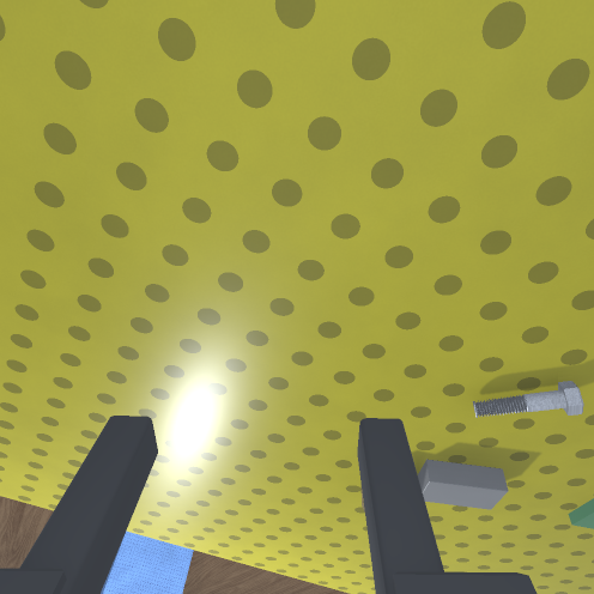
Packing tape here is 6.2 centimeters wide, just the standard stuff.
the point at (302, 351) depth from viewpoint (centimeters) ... 23.8
